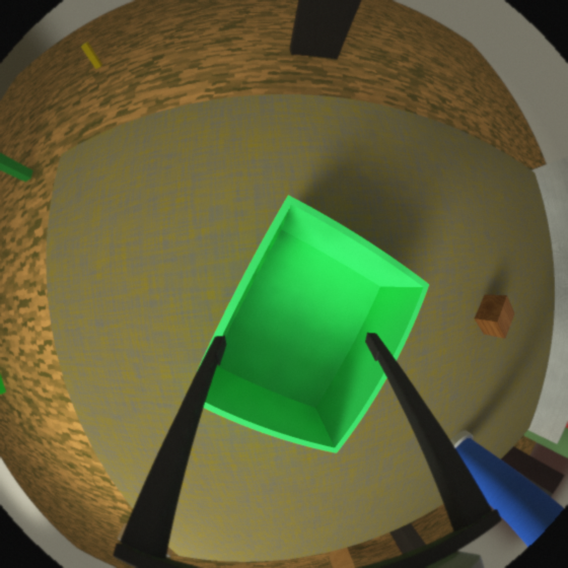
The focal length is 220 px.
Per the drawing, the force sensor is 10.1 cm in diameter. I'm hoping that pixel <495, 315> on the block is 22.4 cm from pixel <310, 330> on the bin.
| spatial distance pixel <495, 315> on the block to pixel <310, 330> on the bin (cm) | 30.8 |
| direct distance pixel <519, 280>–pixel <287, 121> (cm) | 58 |
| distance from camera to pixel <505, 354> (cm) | 30 |
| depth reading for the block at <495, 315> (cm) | 24.1 |
